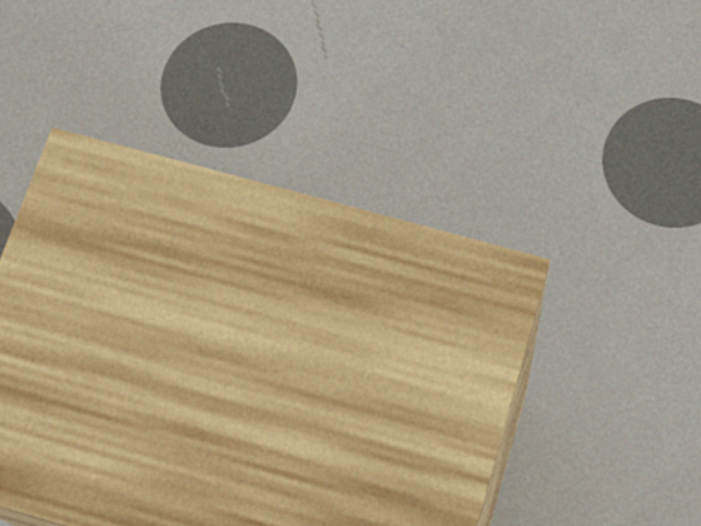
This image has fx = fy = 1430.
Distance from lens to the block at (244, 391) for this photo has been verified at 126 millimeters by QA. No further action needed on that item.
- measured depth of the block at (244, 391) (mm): 126
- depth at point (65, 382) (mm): 128
